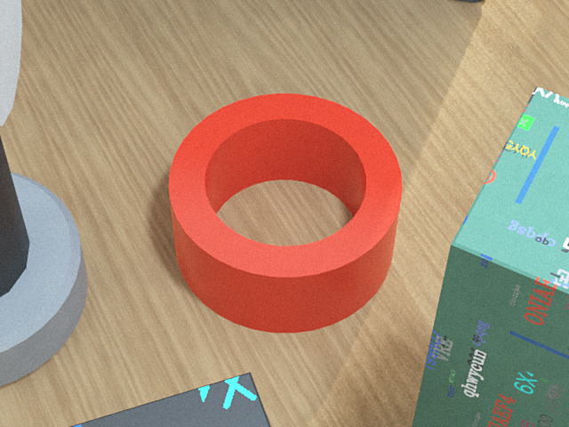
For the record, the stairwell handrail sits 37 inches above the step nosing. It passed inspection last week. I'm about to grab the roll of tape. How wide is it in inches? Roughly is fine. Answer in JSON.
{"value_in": 4}
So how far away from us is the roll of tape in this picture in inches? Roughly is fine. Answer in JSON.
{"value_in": 24}
